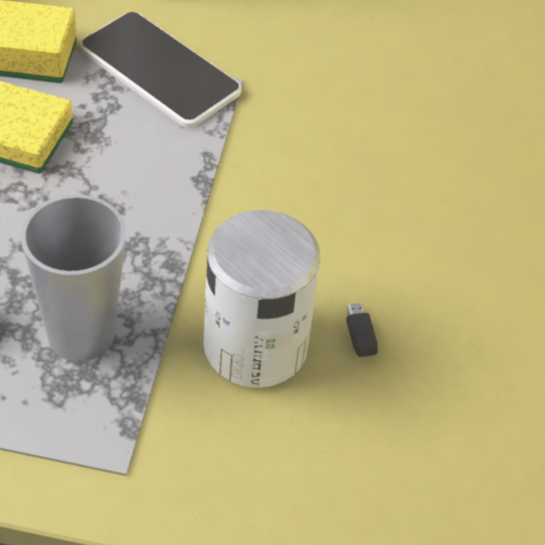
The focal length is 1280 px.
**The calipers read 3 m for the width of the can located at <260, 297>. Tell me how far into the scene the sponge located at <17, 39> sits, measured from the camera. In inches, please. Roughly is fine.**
42 in

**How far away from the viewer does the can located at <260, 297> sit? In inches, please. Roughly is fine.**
32 in

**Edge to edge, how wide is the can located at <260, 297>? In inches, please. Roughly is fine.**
That 3 m doesn't fit this picture. I'd estimate 3 in.

